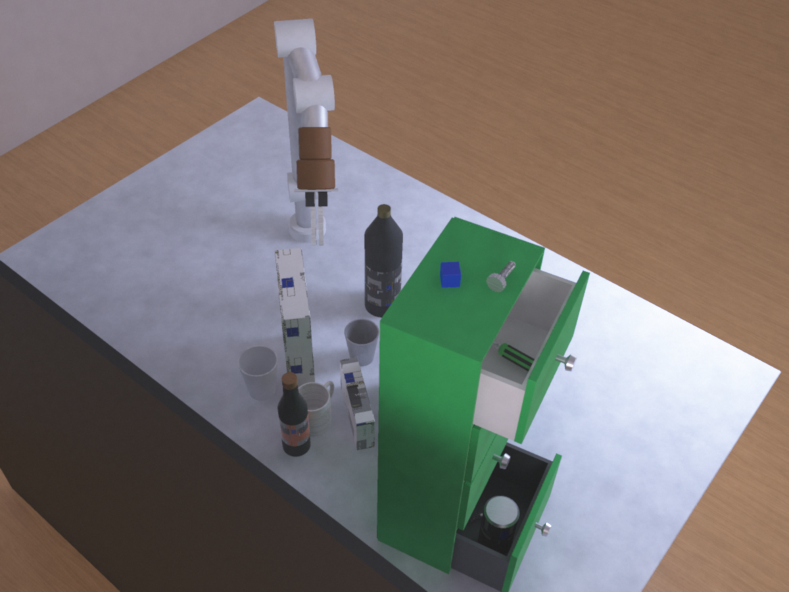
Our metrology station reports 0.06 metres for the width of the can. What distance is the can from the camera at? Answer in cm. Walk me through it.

Actual size ~ 6.0 cm (your figure)
Edges: (481, 520), (516, 528)
Size in pixels = sqrt((516 - 481)**2 + (528 - 520)**2) = 36 px
Focal length ~ 860 px
Depth = focal length * actual size / size in pixels = 860 * 6.0 / 36 = 143.3 cm
